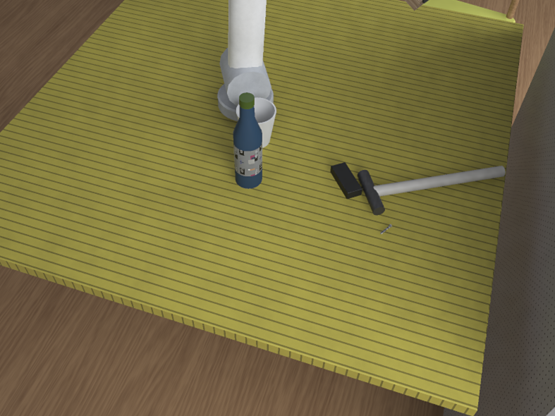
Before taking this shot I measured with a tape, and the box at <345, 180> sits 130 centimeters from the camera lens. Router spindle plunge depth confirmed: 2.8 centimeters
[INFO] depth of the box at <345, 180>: 130 centimeters
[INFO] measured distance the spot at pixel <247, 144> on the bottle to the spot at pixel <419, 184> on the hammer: 39 centimeters
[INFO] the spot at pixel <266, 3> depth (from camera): 179 centimeters
